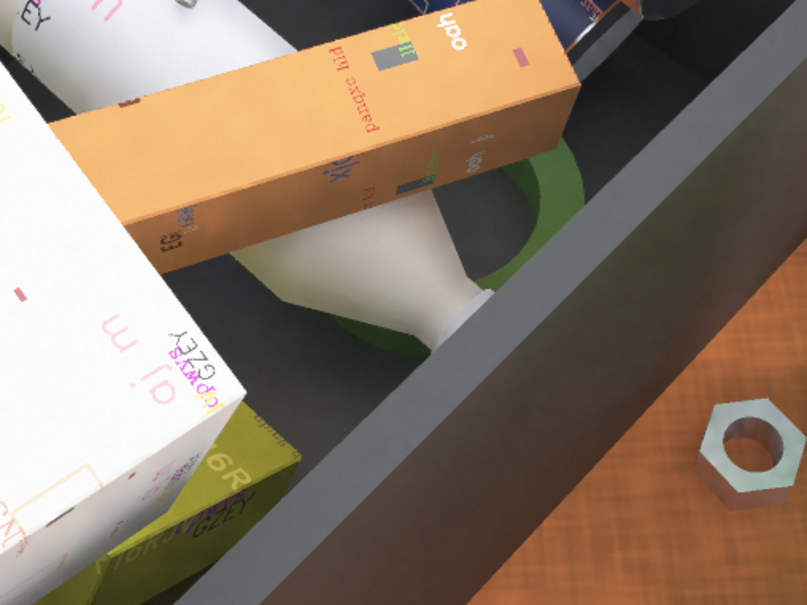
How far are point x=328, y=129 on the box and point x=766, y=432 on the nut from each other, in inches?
7.8 inches.

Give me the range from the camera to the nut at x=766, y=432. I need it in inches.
21.1 inches.

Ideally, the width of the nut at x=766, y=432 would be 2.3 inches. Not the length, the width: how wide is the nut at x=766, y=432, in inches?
1.3 inches.

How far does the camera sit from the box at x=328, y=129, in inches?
17.9 inches.

